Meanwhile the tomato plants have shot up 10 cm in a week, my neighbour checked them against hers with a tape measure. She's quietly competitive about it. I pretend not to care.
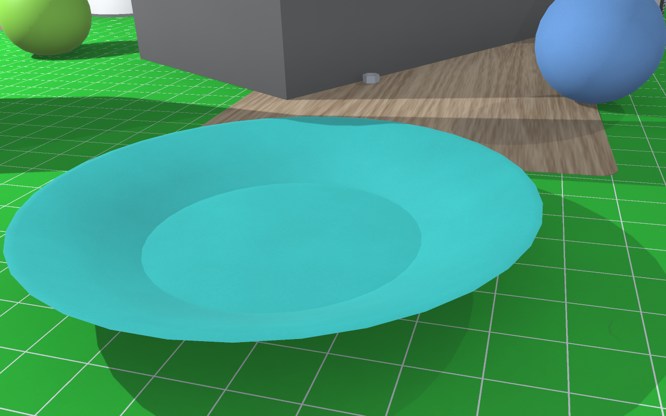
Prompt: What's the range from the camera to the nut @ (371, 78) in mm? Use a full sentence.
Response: The nut @ (371, 78) sits 423mm from the camera.

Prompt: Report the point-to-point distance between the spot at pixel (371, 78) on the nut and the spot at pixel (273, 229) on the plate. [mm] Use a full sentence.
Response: The distance from the spot at pixel (371, 78) on the nut to the spot at pixel (273, 229) on the plate is 224mm.

